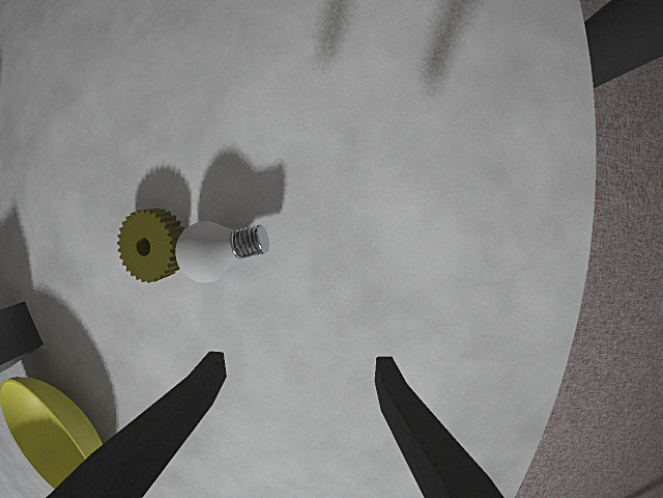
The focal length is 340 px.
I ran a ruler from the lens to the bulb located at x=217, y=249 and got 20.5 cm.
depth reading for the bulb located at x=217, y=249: 20.5 cm
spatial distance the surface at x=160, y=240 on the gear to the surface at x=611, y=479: 215.3 cm
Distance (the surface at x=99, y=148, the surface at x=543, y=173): 35.6 cm
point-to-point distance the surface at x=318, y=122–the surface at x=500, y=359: 21.7 cm
